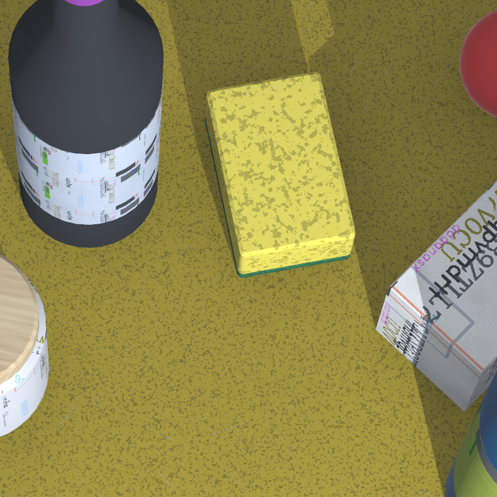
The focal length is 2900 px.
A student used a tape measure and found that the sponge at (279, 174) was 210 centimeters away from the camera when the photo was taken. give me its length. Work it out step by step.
Depth = 210.0 cm, as given
Opposite edges: (260, 81), (299, 267)
Apparent span = sqrt((299 - 260)**2 + (267 - 81)**2) = 190 px
Real span = depth * apparent span / focal length = 210.0 * 190 / 2900 = 13.8 cm
